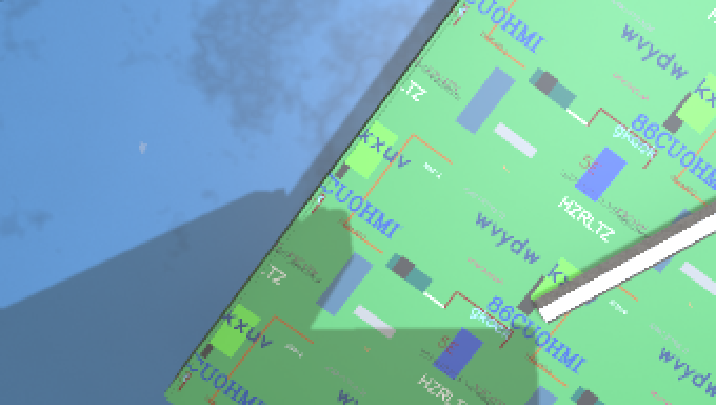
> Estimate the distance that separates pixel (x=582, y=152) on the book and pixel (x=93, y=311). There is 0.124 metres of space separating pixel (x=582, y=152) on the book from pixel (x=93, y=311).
0.124 metres
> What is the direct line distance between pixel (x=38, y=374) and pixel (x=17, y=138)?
~0.058 metres
